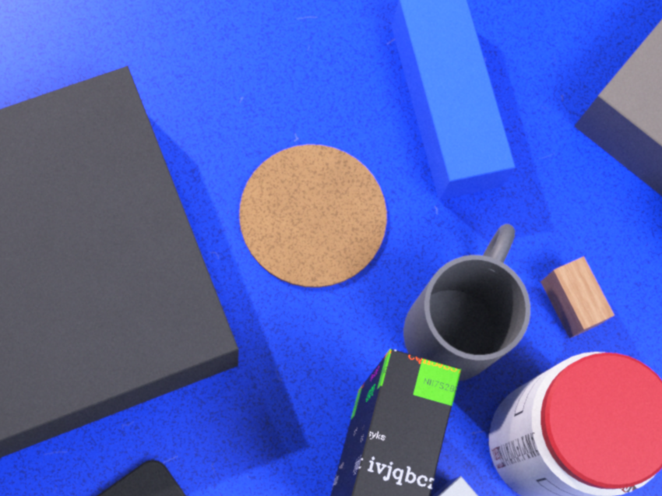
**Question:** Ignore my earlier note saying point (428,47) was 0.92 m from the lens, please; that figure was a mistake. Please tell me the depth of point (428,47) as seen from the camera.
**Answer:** 0.84 m

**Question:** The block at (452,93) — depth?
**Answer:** 0.83 m

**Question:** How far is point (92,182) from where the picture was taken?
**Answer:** 0.77 m

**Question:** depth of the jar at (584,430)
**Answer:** 0.68 m

